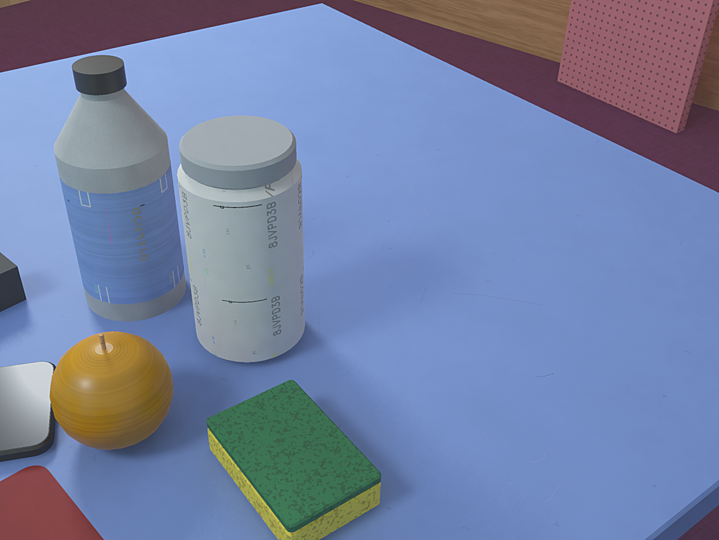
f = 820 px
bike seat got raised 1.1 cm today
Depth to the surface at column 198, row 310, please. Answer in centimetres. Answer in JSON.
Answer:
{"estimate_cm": 51.5}
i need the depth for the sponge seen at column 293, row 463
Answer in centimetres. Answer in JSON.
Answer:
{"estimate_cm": 43.1}
